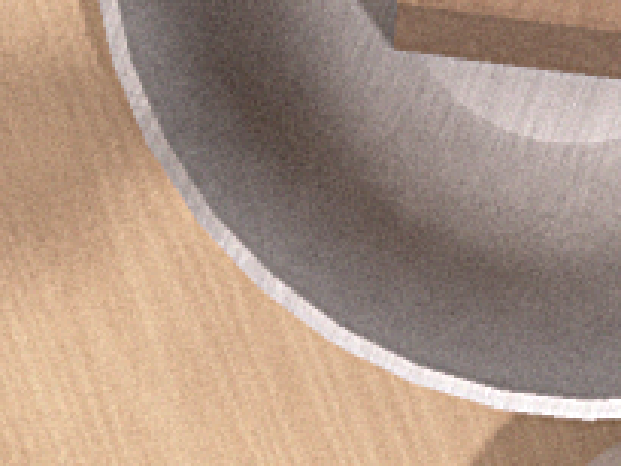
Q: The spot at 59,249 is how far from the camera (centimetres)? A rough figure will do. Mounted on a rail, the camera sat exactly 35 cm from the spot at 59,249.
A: 35
